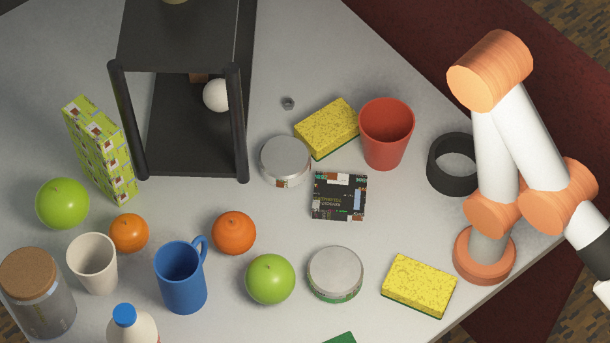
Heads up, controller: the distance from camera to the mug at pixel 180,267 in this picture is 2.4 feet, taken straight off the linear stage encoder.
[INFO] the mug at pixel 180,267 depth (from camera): 2.4 feet
